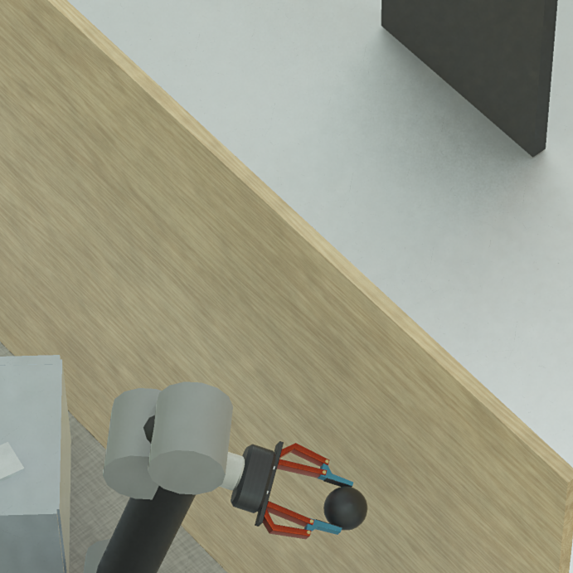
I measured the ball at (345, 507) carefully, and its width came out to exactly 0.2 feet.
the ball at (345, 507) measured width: 0.2 feet.
